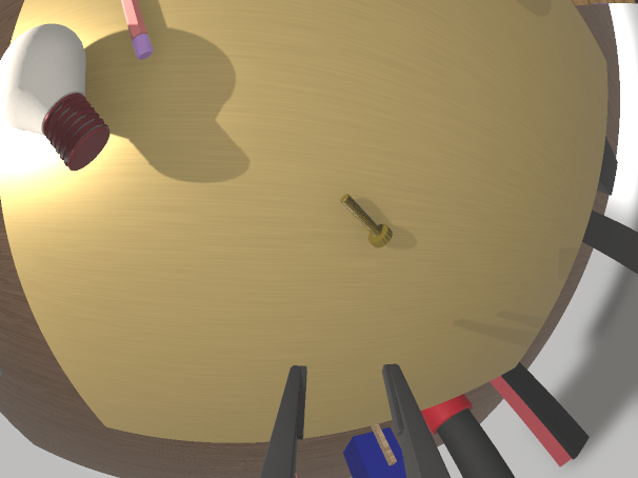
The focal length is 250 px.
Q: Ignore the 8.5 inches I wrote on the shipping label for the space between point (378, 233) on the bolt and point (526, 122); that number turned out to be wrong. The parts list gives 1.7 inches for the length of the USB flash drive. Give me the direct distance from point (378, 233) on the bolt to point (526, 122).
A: about 6.9 inches
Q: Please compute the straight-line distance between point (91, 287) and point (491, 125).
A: about 11.9 inches
